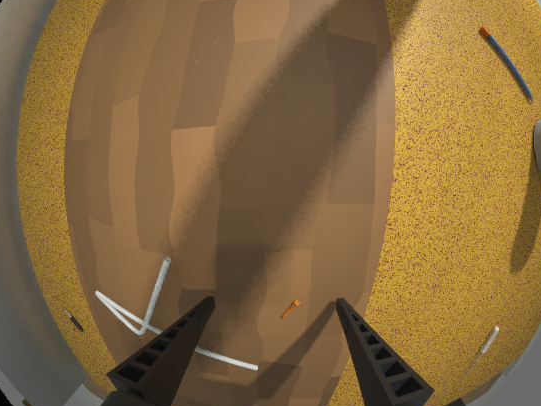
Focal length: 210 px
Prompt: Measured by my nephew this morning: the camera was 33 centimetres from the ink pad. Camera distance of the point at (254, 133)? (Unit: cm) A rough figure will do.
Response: 13 centimetres.

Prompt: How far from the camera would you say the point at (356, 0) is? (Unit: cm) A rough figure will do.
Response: 11 centimetres.

